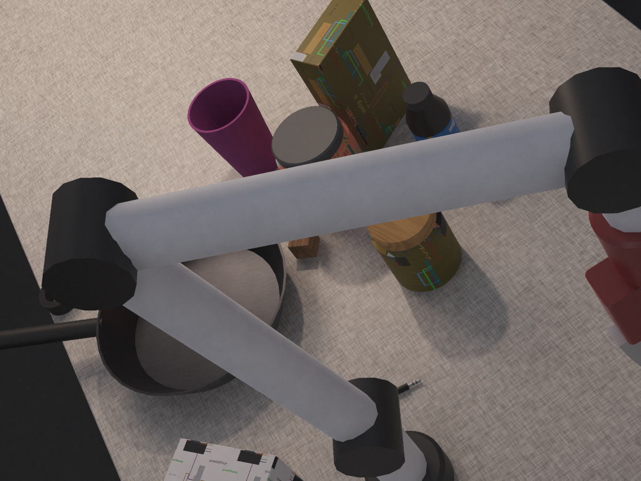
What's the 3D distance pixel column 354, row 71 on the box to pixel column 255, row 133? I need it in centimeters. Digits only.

15

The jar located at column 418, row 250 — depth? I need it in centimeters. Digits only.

112.2

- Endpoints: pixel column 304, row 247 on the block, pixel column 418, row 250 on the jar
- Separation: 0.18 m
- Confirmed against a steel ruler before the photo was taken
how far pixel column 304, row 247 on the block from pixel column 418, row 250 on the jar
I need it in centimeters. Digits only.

18

